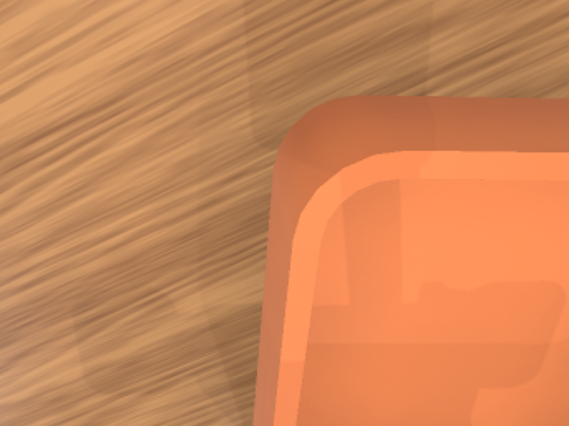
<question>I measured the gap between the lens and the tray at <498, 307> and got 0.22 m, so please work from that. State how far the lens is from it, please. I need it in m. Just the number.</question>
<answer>0.22</answer>
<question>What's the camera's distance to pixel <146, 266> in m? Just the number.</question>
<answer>0.2</answer>
